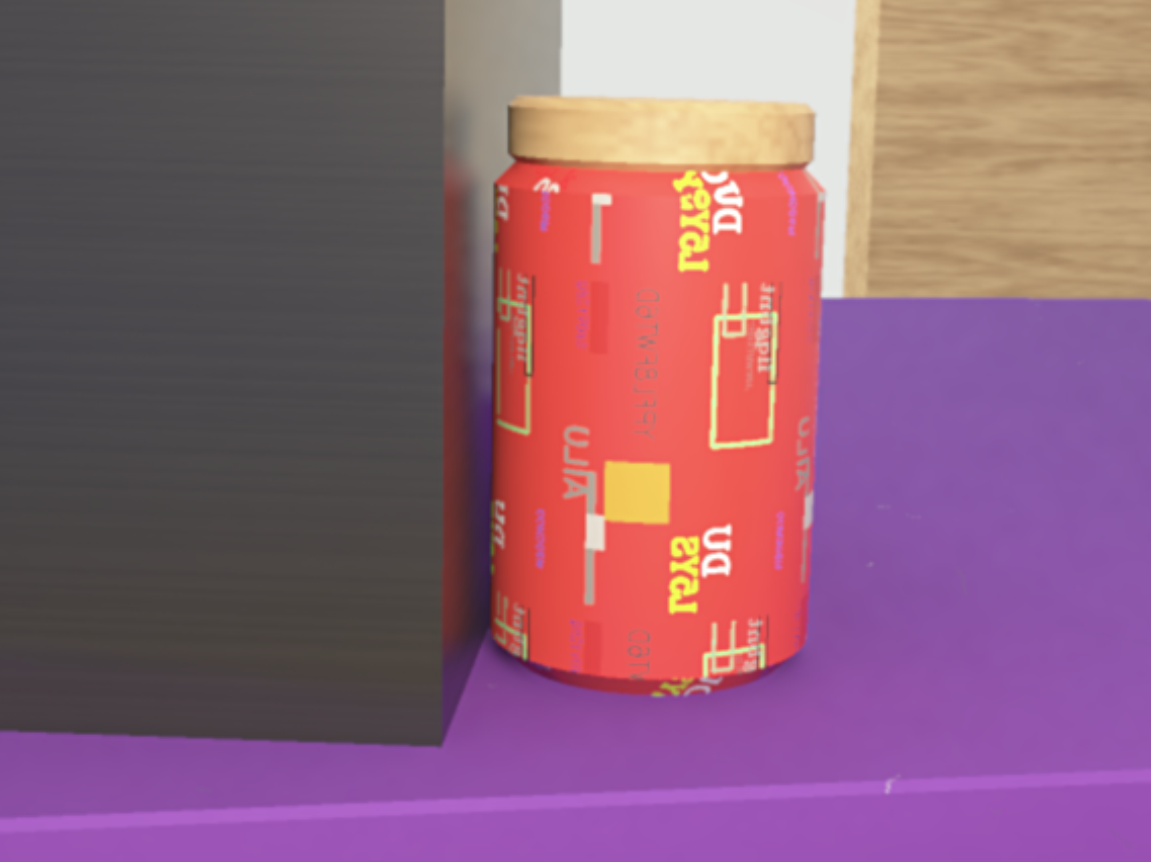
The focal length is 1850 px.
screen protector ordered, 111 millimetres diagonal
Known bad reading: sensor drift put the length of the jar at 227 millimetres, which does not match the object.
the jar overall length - 135 millimetres
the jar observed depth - 410 millimetres
